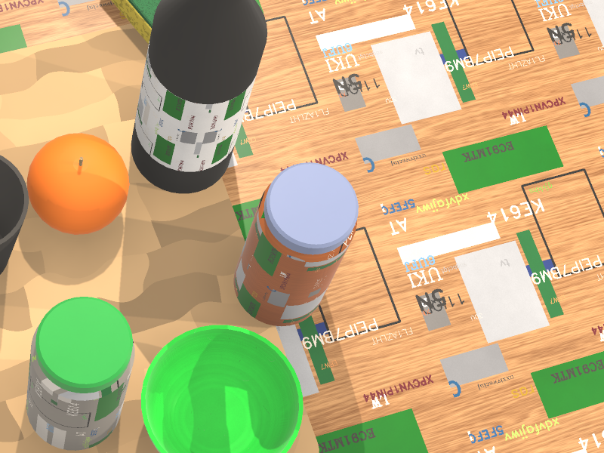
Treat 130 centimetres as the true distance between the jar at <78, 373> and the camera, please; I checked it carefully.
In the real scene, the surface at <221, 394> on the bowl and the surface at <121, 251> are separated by 15.1 centimetres, point to point.
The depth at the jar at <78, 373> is 130 centimetres.
